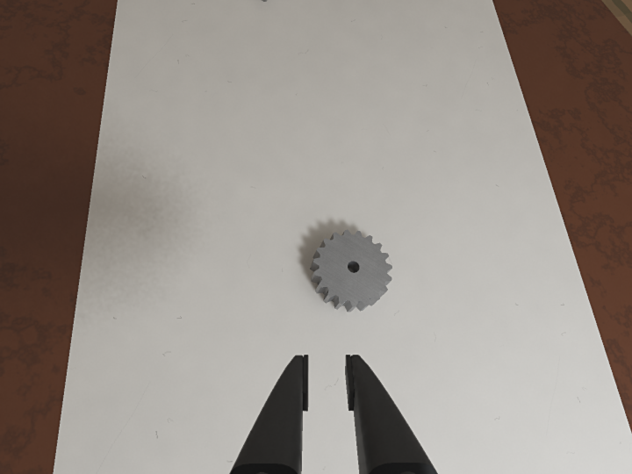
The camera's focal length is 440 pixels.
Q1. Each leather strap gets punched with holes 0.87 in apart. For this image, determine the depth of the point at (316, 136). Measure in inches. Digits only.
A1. 13

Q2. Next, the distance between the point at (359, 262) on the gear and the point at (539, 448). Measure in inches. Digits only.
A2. 6

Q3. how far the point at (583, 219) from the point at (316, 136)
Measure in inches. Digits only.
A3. 9

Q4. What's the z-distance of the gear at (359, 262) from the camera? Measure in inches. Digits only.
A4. 11

